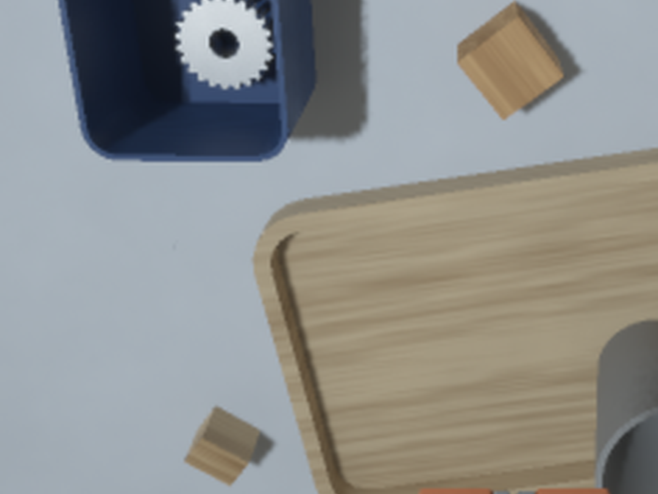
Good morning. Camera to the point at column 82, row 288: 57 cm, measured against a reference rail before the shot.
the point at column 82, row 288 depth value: 57 cm.
